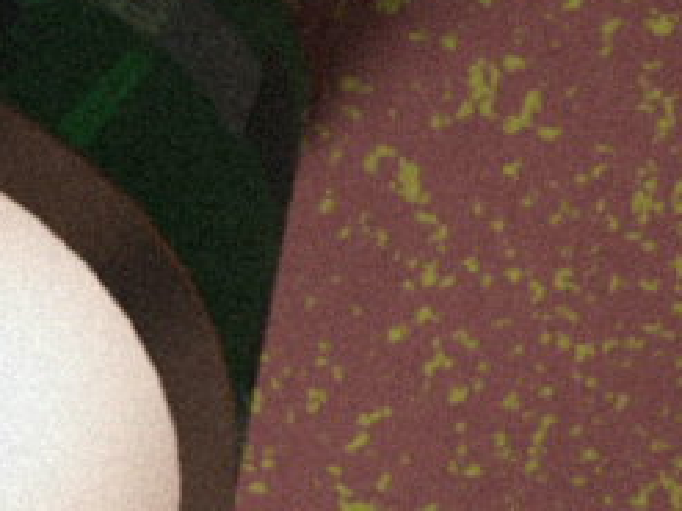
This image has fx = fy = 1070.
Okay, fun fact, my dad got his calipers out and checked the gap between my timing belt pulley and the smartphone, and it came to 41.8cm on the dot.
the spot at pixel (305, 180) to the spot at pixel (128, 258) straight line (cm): 12.5
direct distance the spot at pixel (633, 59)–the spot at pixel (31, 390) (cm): 14.3
